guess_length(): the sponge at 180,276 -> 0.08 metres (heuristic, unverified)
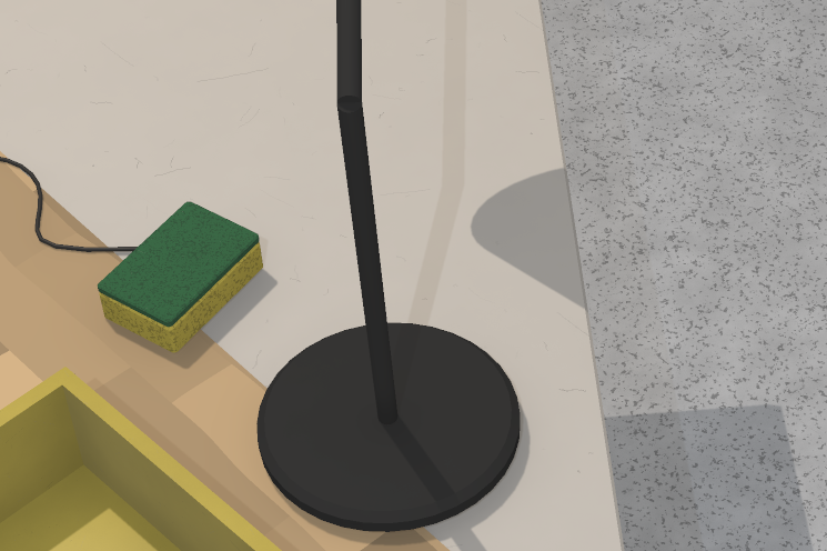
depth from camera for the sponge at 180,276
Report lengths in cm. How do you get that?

Actual size: about 9.7 cm
Edge pixels: (126, 328), (235, 223)
Size in the image = sqrt((235 - 126)^2 + (328 - 223)^2) = 151 px
Focal length: about 2140 px
Distance from the camera = focal length * actual size / size in the image = 2140 * 9.7 / 151 = 137.5 cm
